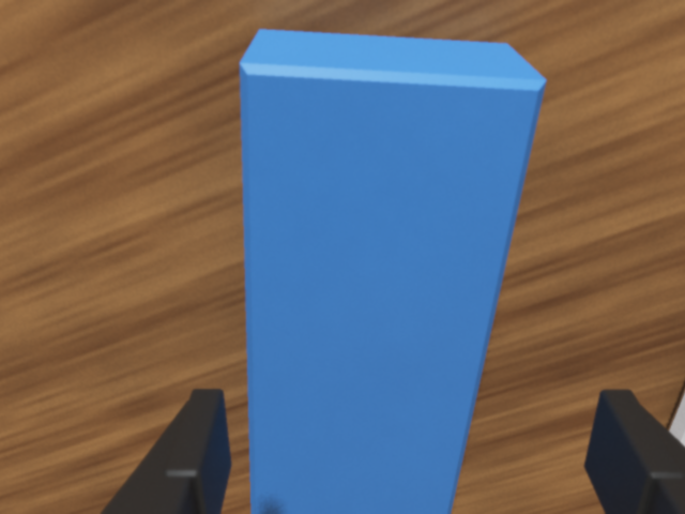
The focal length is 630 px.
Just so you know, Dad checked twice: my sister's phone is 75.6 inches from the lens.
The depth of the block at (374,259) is 4.9 inches.
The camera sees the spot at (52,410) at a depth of 7.4 inches.
